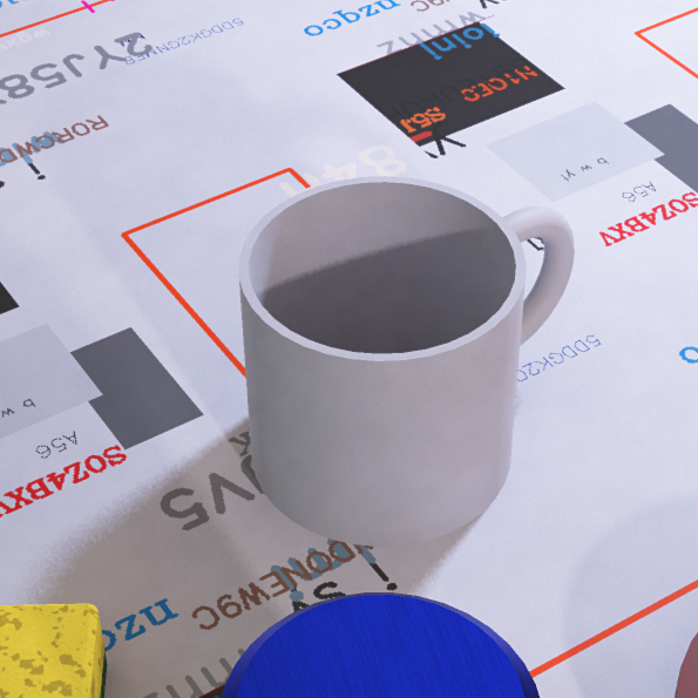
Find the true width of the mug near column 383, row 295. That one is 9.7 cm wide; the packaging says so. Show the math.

Actual span ≈ 9.7 cm (your figure)
There's nothing to calculate: the width is 9.7 cm.
